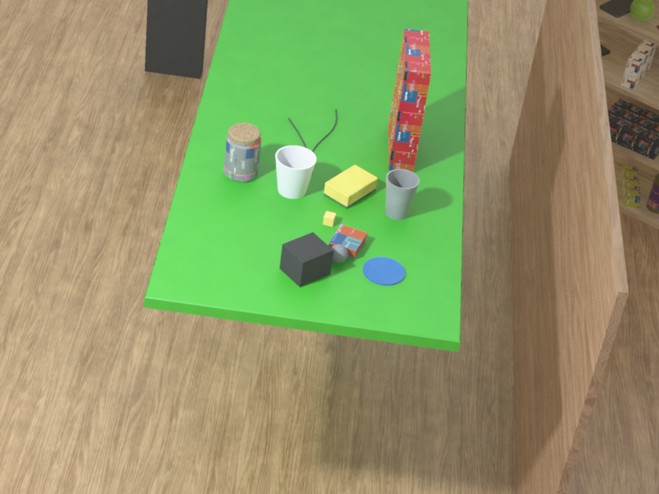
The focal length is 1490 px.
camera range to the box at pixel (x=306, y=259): 3 meters
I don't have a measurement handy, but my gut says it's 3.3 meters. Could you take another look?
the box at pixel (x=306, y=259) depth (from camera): 3 meters
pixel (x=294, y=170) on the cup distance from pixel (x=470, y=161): 1.8 meters
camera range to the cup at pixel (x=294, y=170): 3.2 meters
